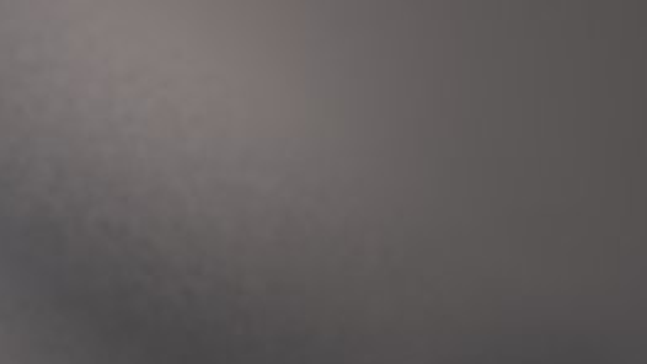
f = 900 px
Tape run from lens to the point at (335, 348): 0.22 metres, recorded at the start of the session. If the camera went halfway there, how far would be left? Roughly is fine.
0.11 metres
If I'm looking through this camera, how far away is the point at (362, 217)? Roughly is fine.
0.22 metres
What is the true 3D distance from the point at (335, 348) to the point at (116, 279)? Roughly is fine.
0.06 metres
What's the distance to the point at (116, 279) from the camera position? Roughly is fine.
0.22 metres
